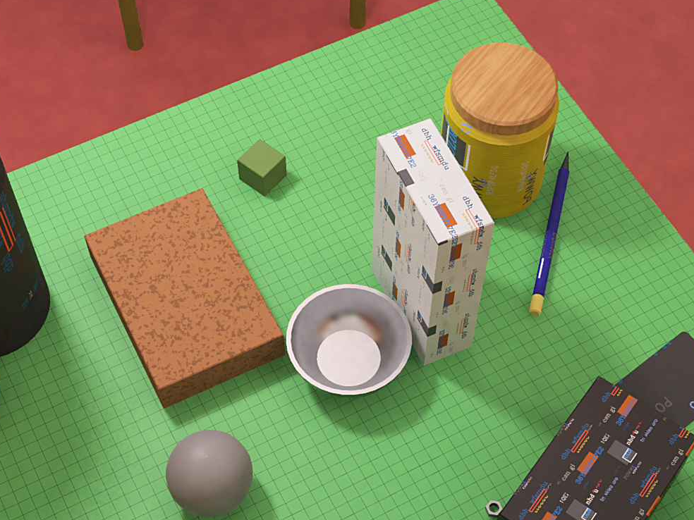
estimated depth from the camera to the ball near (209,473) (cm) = 83
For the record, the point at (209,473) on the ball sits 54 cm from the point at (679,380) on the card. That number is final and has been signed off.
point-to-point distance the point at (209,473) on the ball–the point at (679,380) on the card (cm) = 54
